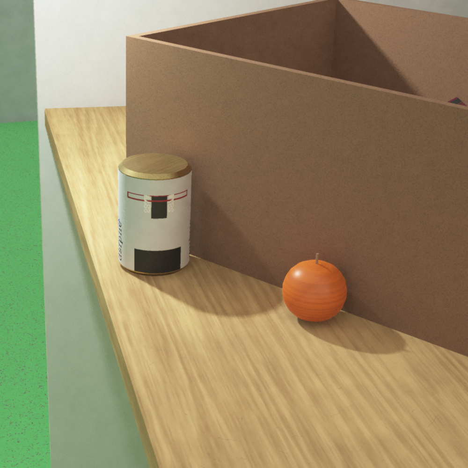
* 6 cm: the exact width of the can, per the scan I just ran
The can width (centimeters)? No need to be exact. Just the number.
6

